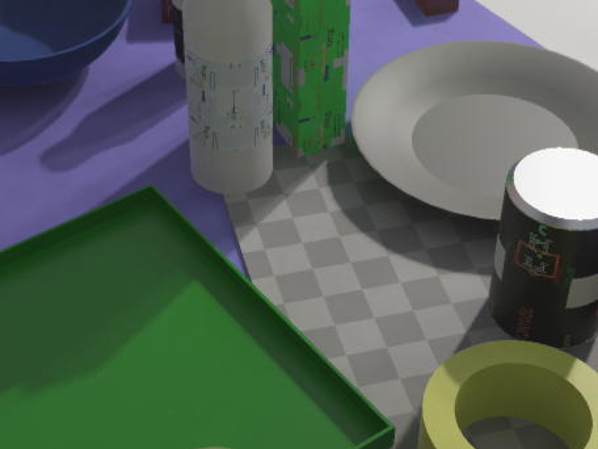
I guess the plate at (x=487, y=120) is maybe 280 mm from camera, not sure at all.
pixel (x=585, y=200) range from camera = 756 mm
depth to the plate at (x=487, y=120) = 986 mm
